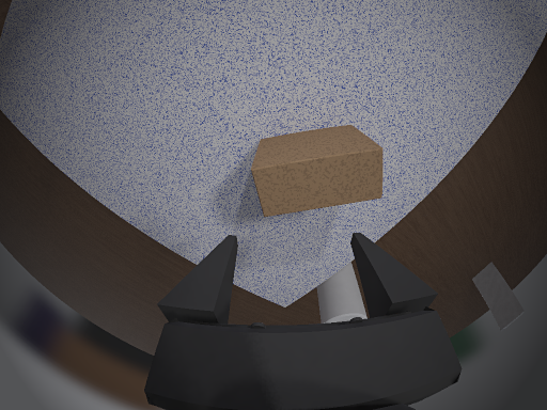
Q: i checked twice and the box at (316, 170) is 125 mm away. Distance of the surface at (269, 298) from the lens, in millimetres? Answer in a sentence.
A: The camera is 299 mm from the surface at (269, 298).
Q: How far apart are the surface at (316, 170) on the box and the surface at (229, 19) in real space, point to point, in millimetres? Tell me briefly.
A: Straight line: 137 mm.
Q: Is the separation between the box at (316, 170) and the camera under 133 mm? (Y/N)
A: Y.
